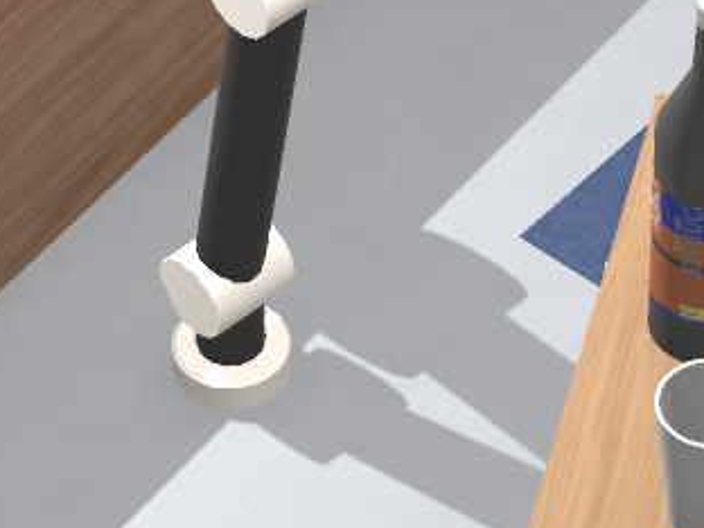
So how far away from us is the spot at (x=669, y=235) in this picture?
10.8 ft
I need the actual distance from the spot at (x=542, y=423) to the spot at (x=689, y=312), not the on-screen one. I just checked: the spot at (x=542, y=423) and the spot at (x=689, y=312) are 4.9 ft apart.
4.9 ft
